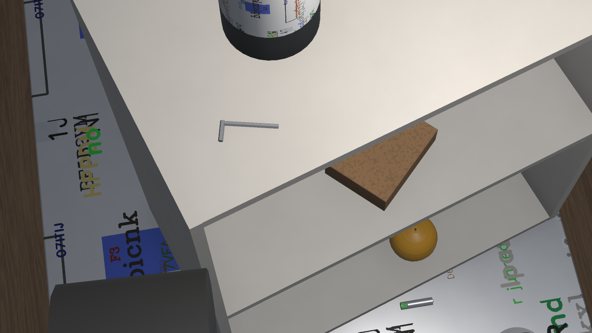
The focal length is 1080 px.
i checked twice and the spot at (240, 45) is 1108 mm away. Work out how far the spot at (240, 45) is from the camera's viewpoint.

1108 mm

